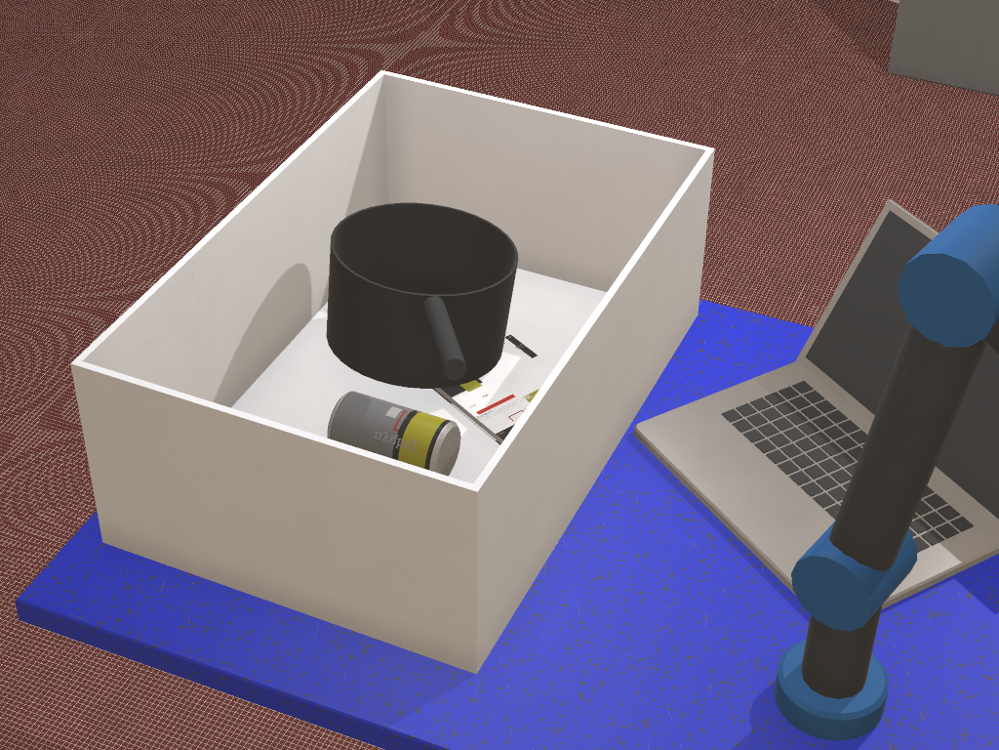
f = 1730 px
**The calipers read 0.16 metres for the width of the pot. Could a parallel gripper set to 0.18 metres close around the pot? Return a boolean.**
True

